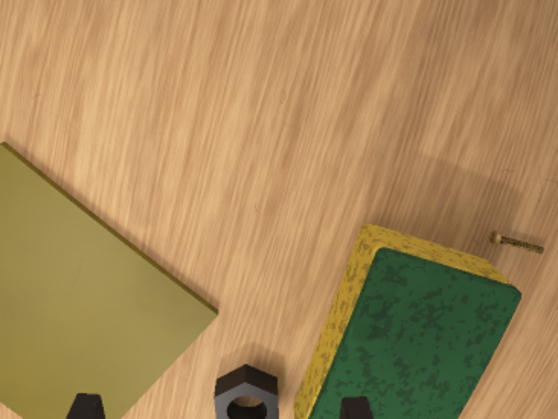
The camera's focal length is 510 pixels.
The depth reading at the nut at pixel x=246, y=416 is 19.9 cm.
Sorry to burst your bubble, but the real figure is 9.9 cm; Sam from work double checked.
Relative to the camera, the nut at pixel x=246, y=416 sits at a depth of 9.9 cm.
